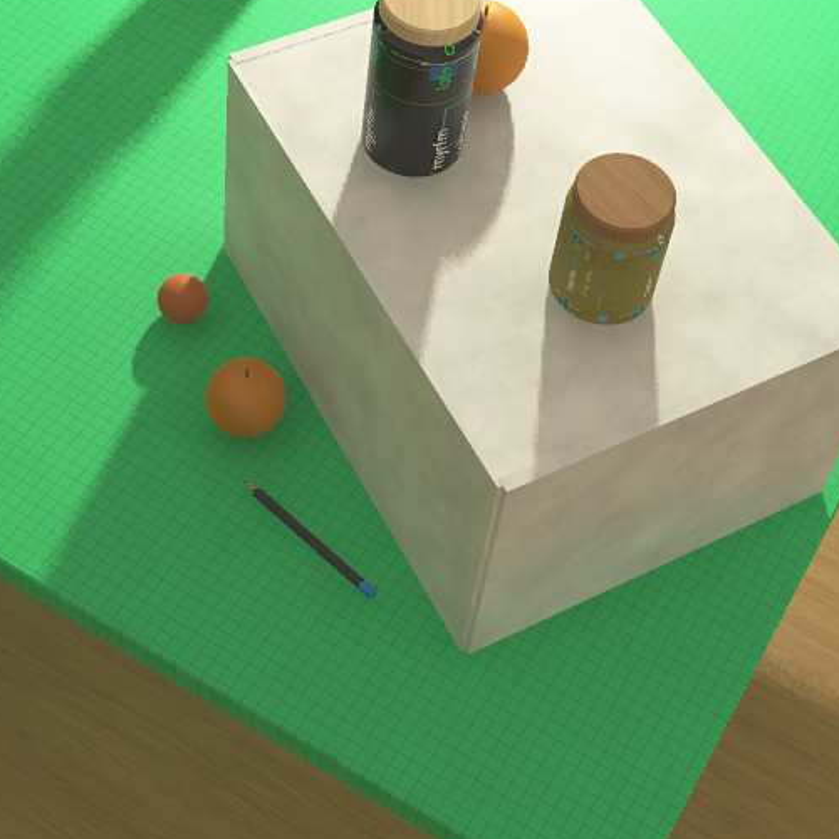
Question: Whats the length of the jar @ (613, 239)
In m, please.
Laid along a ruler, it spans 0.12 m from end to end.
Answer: 0.12 m

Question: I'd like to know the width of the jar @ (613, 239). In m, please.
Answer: around 0.07 m

